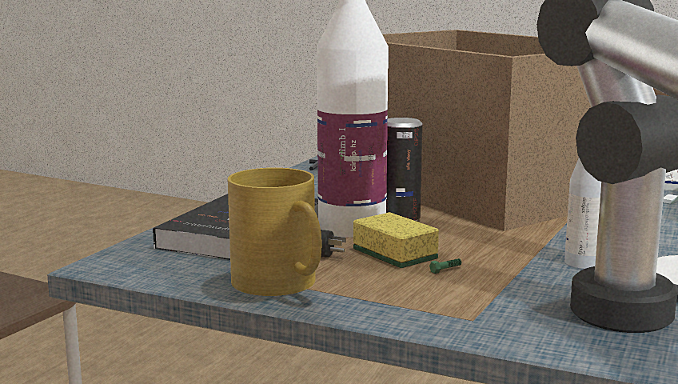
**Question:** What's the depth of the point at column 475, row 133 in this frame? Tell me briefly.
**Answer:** Roughly 1.14 m.

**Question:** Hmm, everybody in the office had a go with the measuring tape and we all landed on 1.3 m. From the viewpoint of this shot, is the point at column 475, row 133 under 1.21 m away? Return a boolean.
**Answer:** False

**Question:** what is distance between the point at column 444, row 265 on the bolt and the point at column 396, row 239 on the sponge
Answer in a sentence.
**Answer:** It comes to 0.07 m.

